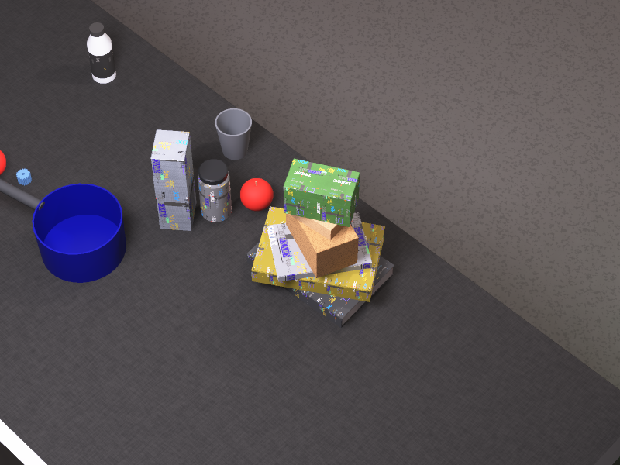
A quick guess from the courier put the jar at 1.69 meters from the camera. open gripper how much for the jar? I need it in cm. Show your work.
Depth ≈ 266.8 cm
Opposite edges: (199, 191), (229, 189)
Size in pixels = √((229 − 199)² + (191 − 189)²) = 30 px
Focal length ≈ 1390 px
Physical size = depth × size in pixels / focal length = 266.8 × 30 / 1390 = 5.8 cm
